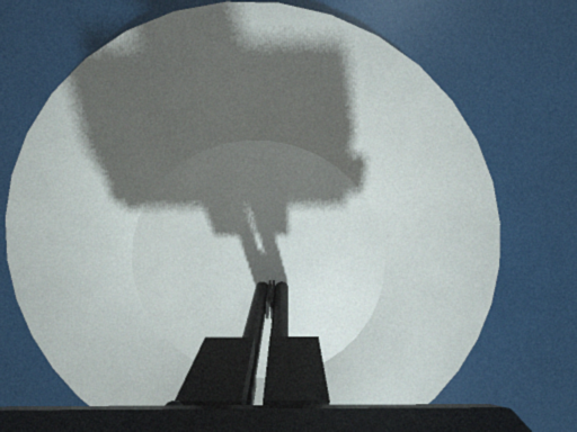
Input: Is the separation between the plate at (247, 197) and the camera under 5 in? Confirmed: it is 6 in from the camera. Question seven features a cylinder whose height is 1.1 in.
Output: Nope.
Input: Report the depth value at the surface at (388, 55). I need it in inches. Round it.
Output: Roughly 5 in.
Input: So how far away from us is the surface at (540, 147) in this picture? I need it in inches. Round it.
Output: Roughly 6 in.
